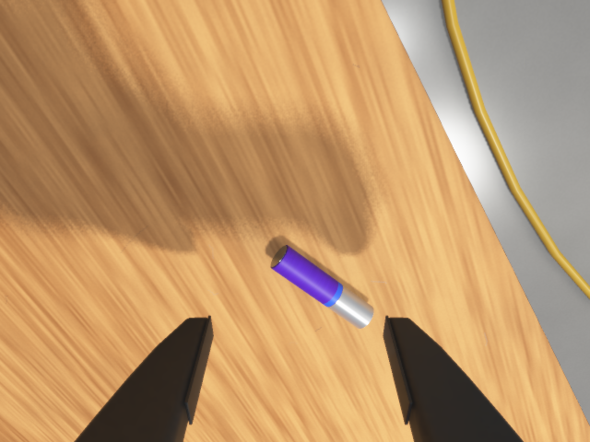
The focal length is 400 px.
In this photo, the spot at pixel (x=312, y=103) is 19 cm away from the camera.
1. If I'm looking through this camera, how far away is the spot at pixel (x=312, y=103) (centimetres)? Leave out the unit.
19
